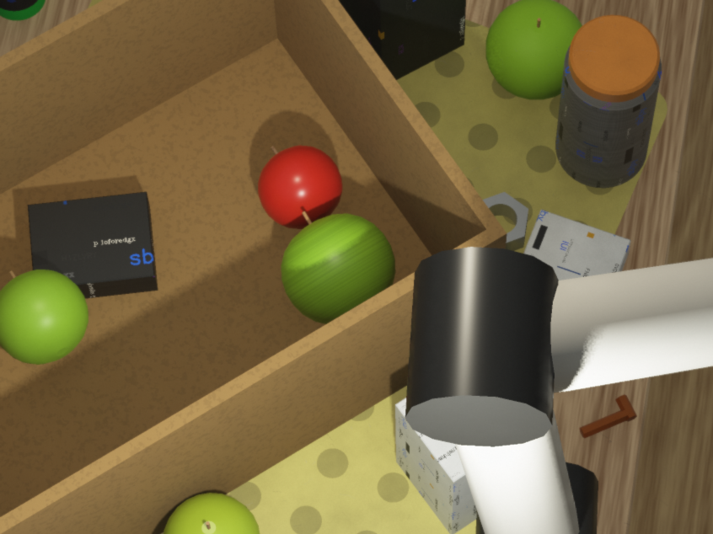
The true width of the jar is 0.07 meters.
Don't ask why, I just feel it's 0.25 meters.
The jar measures 0.07 meters across.
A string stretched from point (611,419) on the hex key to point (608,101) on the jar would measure 0.23 meters.
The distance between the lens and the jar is 1.89 meters.
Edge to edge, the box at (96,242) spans 0.09 meters.
